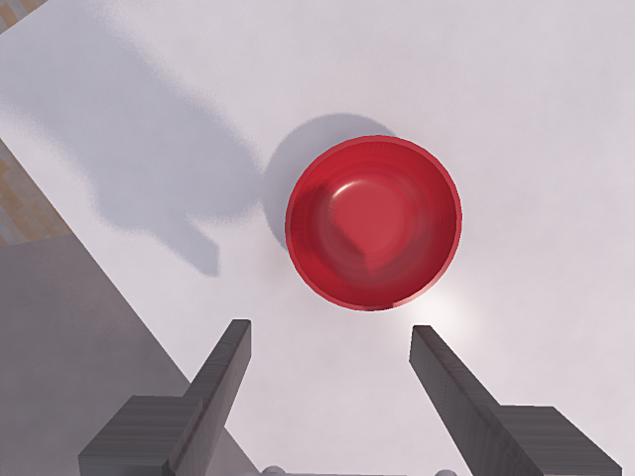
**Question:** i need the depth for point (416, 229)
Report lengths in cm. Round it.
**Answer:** 16 centimetres

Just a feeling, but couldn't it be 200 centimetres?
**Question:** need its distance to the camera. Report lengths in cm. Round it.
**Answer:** 16 centimetres

